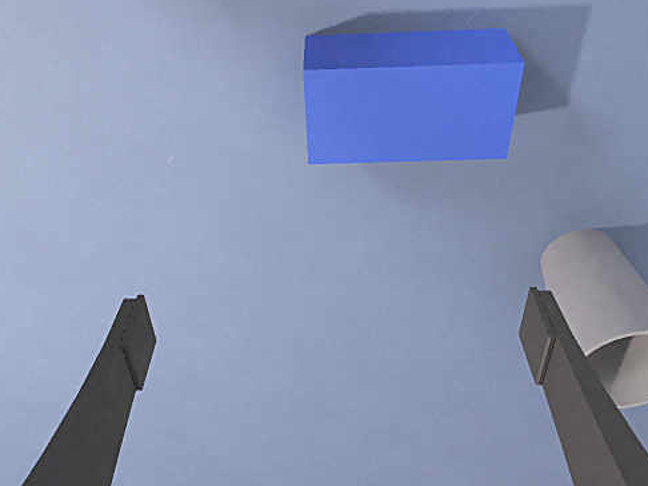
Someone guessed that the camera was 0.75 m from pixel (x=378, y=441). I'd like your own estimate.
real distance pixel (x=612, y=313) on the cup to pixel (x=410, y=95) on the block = 0.18 m
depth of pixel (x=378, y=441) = 0.619 m
